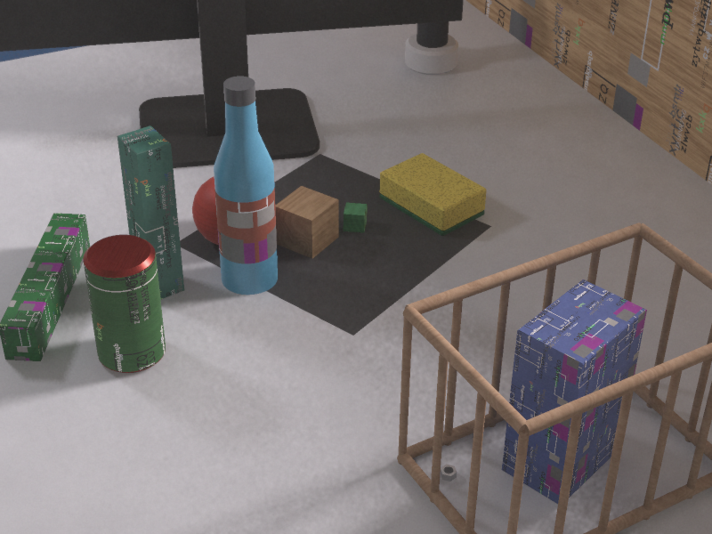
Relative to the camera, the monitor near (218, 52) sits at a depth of 56.9 in.
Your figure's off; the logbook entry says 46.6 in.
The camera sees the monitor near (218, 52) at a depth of 46.6 in.
